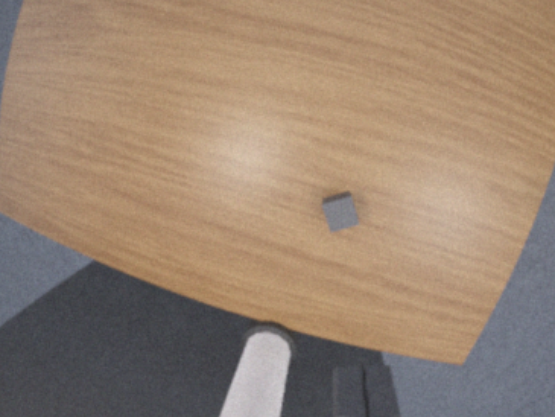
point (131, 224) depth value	50 centimeters
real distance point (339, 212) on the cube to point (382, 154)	10 centimeters
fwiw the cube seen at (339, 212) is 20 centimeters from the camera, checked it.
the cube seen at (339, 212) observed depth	20 centimeters
